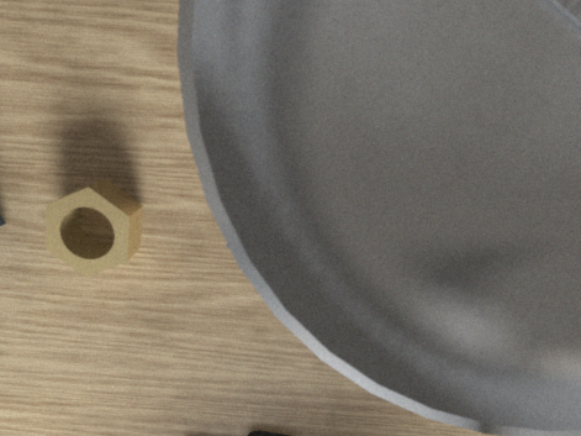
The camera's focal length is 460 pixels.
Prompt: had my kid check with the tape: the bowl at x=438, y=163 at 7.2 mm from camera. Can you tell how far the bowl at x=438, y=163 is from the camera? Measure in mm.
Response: Roughly 143 mm. The 7.2 mm figure must have the wrong number or unit.

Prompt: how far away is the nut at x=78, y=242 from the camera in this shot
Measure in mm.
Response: Approximately 147 mm.

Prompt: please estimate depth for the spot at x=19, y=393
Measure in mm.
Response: Approximately 171 mm.

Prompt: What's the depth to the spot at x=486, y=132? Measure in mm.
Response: Approximately 141 mm.

